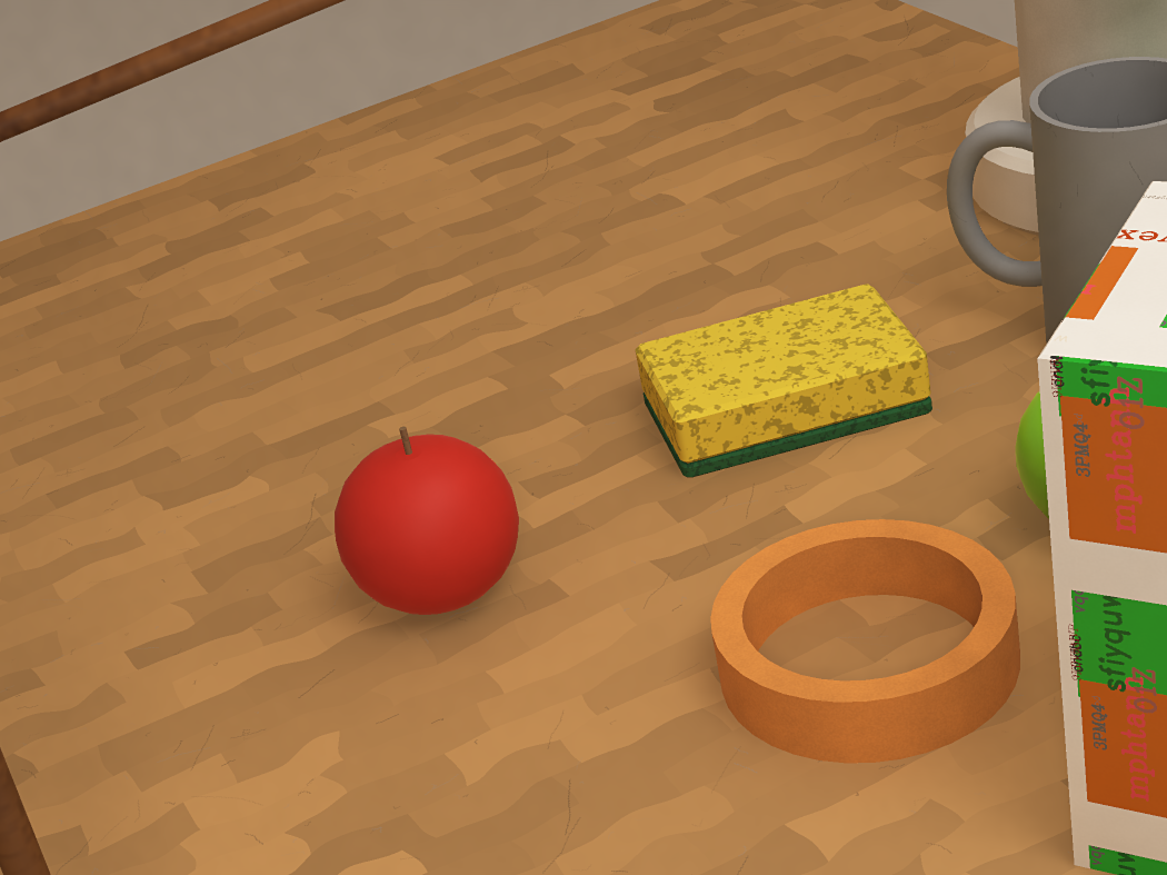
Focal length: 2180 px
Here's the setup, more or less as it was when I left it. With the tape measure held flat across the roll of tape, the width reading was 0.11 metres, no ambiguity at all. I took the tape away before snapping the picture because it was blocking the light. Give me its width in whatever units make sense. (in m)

0.11

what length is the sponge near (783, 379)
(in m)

0.123

